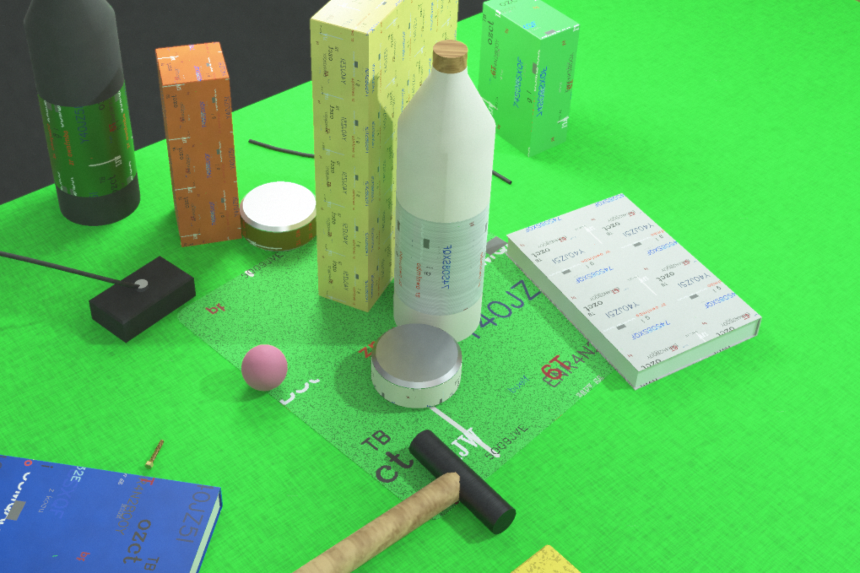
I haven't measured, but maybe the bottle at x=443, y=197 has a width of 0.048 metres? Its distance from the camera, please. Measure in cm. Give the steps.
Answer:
Real span ≈ 8.5 cm
Opposite edges: (396, 188), (490, 192)
Apparent span = √((490 - 396)² + (192 - 188)²) = 94 px
Focal length ≈ 1220 px
Distance from the camera = focal length · real span / apparent span = 1220 · 8.5 / 94 = 110.3 cm
